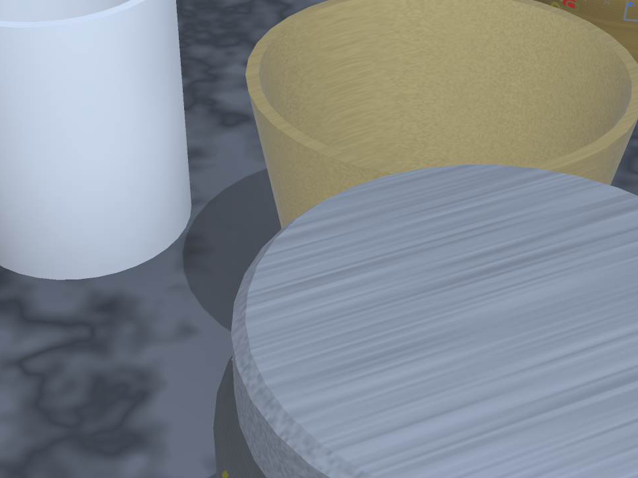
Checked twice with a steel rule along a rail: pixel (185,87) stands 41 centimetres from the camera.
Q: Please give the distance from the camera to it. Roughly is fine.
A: 41 centimetres
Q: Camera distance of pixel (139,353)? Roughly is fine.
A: 30 centimetres
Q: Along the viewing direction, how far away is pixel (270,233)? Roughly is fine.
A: 34 centimetres
